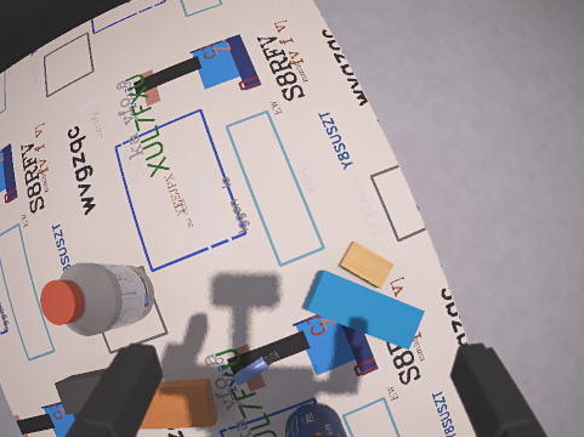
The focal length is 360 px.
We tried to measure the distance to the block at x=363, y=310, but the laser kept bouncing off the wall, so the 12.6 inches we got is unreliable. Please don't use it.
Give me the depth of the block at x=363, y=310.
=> 11 inches
